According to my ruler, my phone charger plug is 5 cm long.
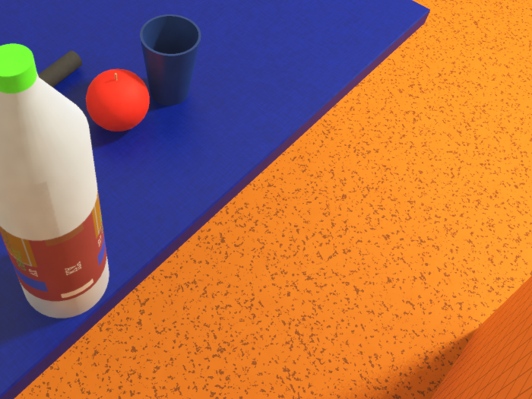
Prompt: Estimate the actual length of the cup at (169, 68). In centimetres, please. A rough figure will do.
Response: 11 cm.

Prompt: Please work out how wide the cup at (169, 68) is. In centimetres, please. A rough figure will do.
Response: Close to 6 cm.

